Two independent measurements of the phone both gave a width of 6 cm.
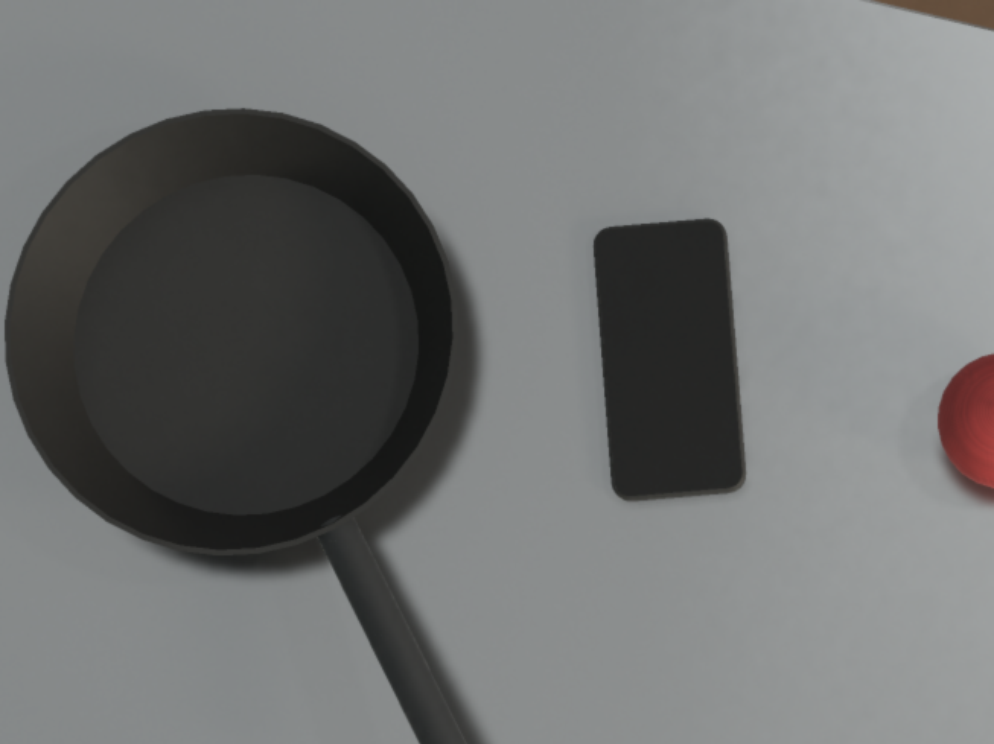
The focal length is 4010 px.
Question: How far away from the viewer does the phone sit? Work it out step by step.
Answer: Actual size = 6.0 cm (given)
Edges: (603, 365), (735, 354)
Apparent size = sqrt((735 - 603)^2 + (365 - 354)^2) = 132 px
Depth = focal length * actual size / apparent size = 4010 * 6.0 / 132 = 182.3 cm
